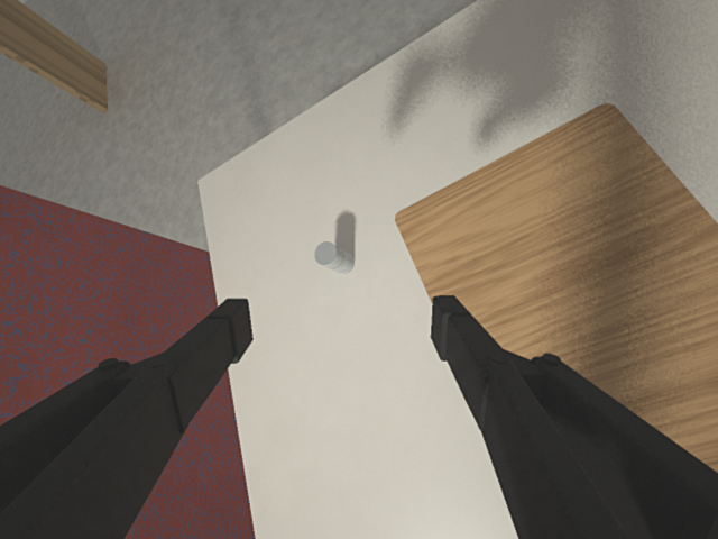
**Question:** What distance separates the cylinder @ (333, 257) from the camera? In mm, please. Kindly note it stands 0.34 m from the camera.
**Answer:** 340 millimetres.

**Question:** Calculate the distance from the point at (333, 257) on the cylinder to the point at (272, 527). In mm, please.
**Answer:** I get 320 millimetres.

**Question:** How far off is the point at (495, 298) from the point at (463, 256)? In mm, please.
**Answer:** Straight line: 55 millimetres.

